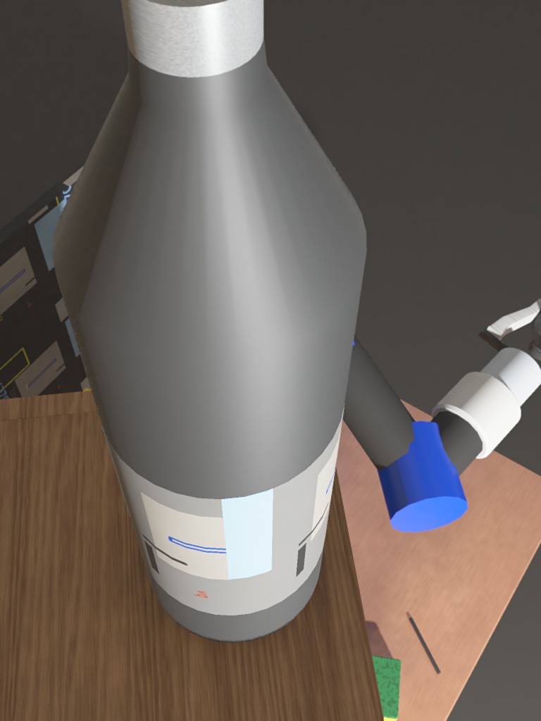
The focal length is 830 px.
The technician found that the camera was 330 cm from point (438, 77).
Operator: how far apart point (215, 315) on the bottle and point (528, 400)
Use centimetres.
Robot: approx. 233.2 centimeters
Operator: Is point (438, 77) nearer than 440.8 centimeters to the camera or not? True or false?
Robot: true
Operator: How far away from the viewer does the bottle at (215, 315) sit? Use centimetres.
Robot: approx. 22.2 centimeters
